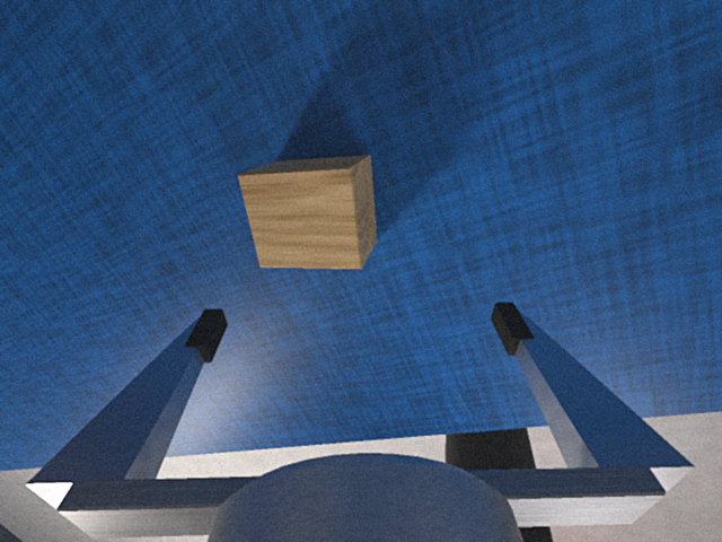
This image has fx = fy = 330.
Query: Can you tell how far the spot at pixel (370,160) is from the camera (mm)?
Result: 157 millimeters.
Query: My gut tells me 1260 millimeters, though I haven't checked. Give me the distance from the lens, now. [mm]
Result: 157 millimeters.
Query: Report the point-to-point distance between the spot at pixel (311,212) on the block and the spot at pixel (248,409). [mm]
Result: 198 millimeters.
